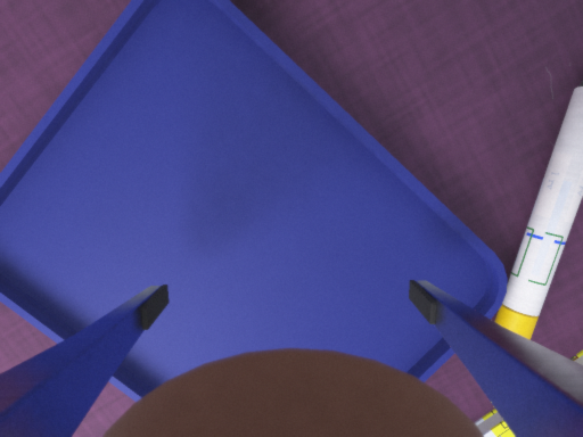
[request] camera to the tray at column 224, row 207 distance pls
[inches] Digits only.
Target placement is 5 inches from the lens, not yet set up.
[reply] 7
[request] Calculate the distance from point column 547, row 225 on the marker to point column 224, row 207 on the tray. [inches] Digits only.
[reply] 5
